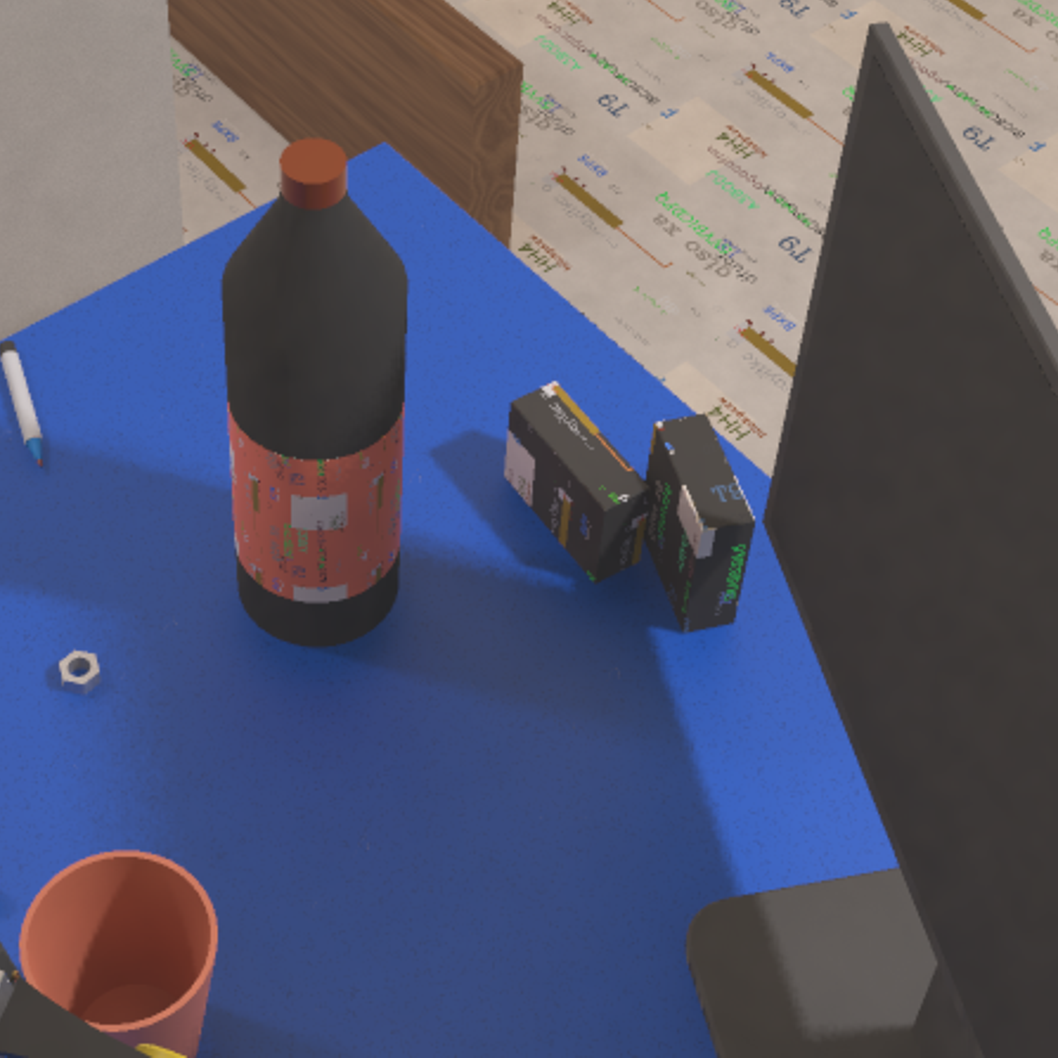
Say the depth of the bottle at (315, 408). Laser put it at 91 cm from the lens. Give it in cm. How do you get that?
Depth ≈ 91.0 cm (given)
Answer: 91.0 cm
